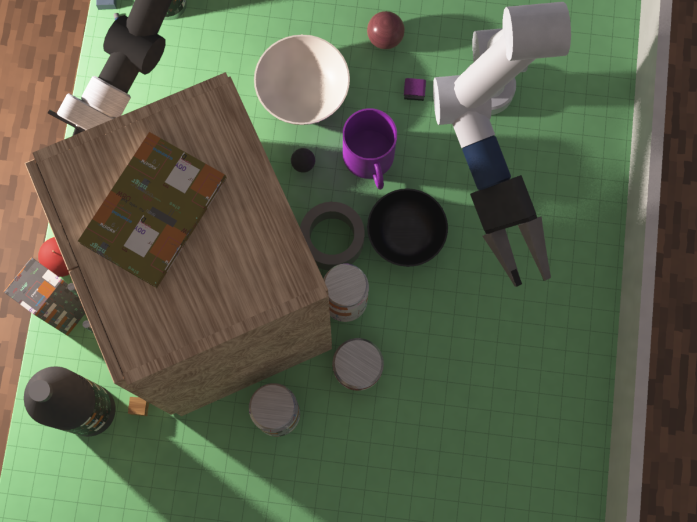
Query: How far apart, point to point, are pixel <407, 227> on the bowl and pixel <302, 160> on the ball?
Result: 0.21m.
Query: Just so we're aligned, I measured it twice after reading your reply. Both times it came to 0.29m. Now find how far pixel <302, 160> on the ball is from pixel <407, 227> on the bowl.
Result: 0.29m.
